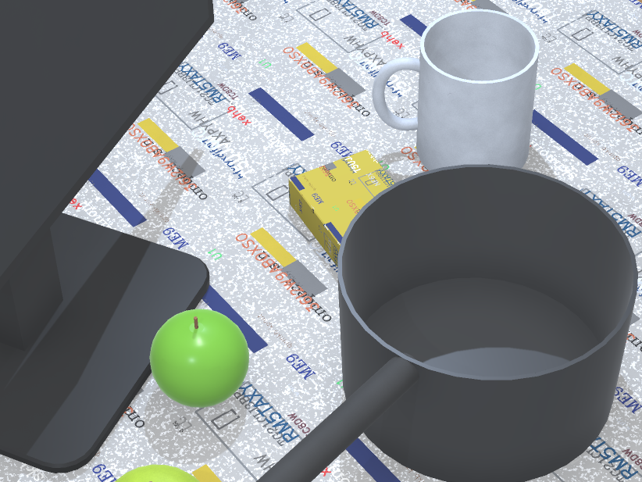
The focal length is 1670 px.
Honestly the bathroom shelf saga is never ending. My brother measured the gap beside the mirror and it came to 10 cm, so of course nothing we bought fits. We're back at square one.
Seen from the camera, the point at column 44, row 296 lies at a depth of 121 cm.
